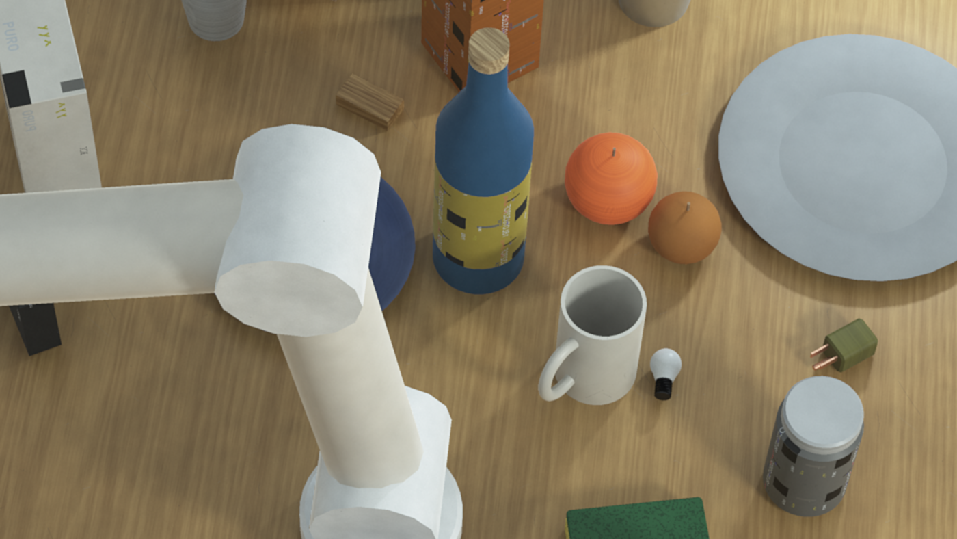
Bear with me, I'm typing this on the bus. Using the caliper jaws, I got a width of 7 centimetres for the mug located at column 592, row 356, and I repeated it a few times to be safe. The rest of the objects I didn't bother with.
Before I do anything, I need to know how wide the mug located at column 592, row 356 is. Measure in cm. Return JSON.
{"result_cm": 7}

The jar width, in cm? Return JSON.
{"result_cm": 7}

